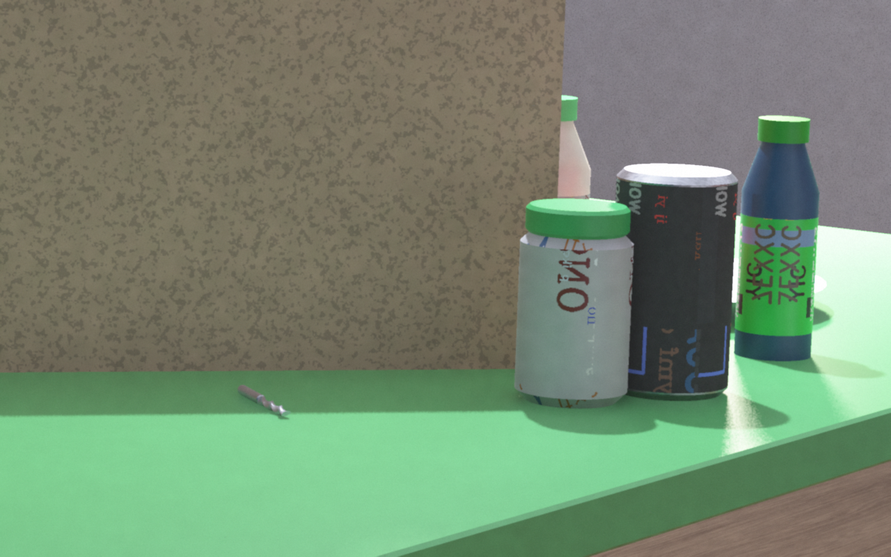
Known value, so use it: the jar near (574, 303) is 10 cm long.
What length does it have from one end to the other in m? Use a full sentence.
The longest visible dimension of the jar near (574, 303) is 0.1 meters.
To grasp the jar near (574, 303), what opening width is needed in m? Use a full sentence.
The span of the jar near (574, 303) from edge to edge is 0.05 meters.
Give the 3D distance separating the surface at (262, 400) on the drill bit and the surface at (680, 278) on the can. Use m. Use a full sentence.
A string stretched from the surface at (262, 400) on the drill bit to the surface at (680, 278) on the can would measure 0.21 meters.
